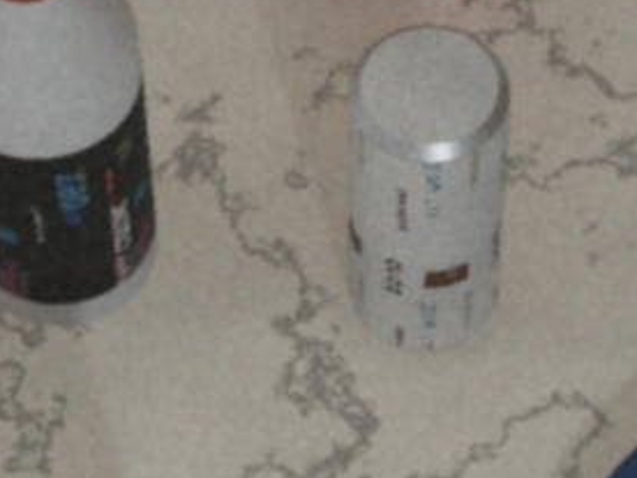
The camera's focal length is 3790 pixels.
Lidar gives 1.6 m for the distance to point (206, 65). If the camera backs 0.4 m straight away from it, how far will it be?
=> 2 m
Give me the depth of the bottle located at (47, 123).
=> 1.41 m
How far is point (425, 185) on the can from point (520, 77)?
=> 0.19 m
